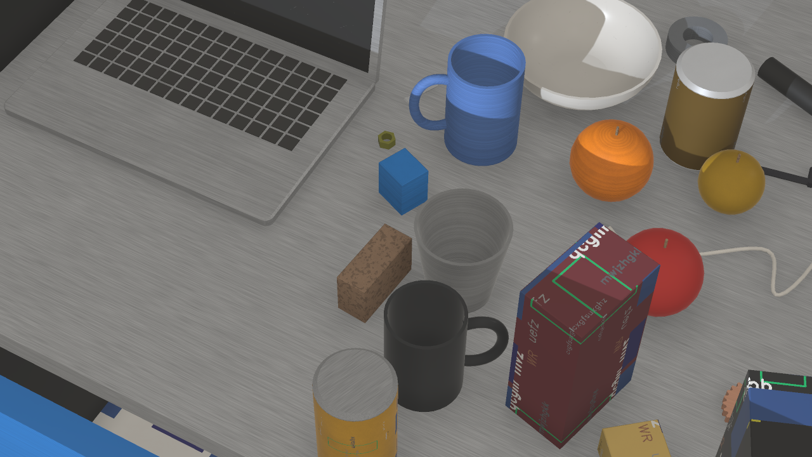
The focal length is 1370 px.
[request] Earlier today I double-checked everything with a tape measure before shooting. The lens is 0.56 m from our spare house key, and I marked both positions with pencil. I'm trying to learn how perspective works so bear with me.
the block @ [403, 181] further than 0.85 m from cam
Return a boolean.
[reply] True
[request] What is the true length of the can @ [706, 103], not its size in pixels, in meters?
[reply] 0.13 m
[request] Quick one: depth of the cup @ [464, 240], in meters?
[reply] 1.26 m
